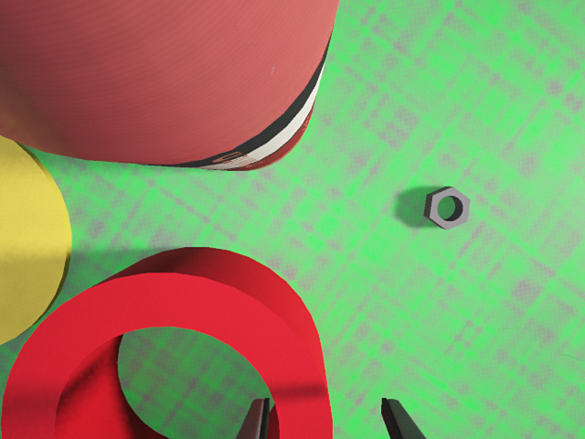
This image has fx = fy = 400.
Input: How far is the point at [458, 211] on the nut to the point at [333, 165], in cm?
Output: 6 cm.
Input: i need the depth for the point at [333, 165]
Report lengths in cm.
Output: 17 cm.
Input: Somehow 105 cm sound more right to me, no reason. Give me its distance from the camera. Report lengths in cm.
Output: 17 cm.
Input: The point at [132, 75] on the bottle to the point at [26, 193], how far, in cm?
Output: 17 cm.
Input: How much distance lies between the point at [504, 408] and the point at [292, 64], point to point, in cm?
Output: 20 cm.
